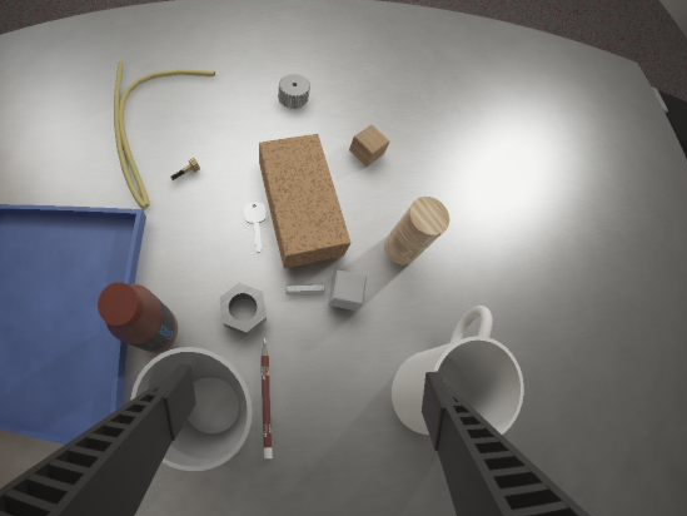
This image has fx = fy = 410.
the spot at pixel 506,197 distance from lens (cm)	46
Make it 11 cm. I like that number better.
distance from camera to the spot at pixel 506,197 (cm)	46
